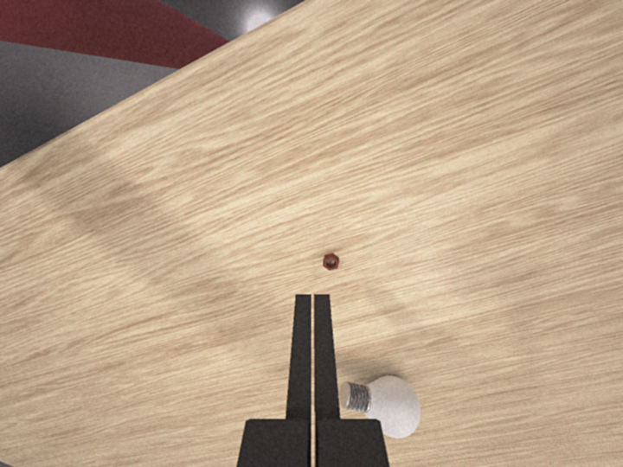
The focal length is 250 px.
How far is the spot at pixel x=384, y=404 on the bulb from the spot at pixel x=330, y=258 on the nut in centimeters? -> 17.4 centimeters
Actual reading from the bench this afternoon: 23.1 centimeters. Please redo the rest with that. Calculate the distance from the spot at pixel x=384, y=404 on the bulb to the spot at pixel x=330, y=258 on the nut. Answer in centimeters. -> 23.1 centimeters
